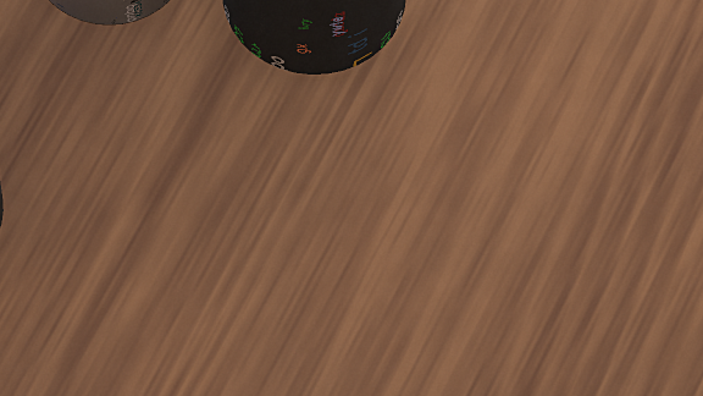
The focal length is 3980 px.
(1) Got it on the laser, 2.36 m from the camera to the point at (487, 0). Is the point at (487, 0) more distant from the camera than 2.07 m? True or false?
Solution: true
